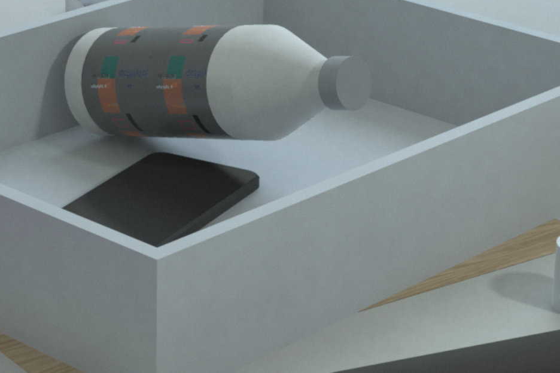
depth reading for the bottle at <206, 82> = 118.7 centimetres
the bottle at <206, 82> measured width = 6.5 centimetres
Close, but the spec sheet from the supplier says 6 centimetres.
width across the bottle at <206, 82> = 6 centimetres
